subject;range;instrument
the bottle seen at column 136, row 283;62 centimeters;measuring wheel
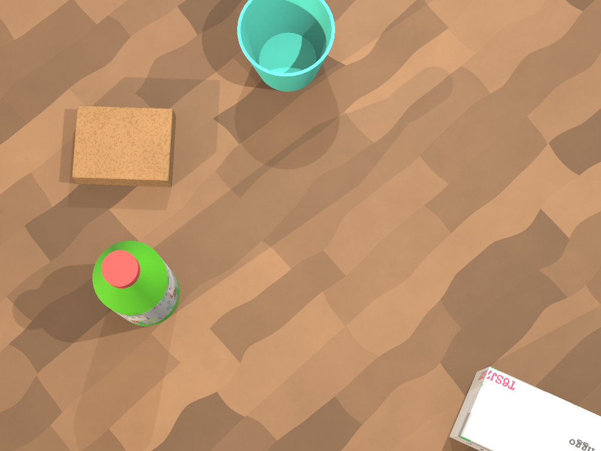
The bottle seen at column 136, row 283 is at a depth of 62 centimeters.
